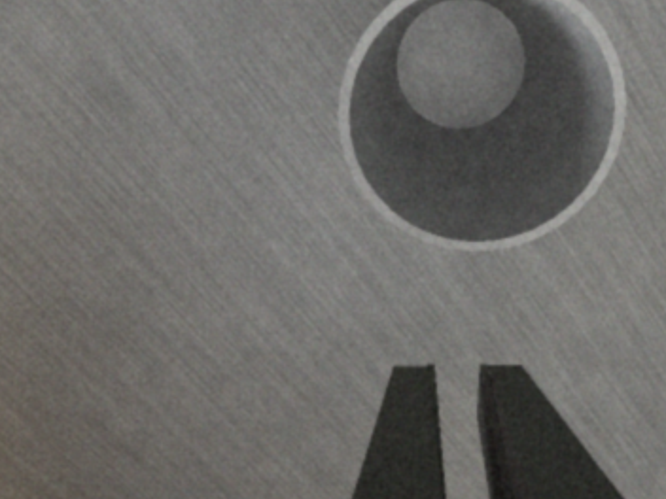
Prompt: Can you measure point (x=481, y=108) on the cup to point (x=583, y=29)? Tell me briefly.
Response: About 95 millimetres, straight-line.

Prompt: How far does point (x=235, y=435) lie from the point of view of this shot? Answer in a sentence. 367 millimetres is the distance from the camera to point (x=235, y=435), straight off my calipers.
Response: The answer is 367 millimetres.

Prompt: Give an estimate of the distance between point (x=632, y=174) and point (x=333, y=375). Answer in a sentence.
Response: I get 165 millimetres.

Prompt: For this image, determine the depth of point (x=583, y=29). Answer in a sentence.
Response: The depth is 189 millimetres.

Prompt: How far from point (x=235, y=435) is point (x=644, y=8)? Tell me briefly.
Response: Straight line: 270 millimetres.

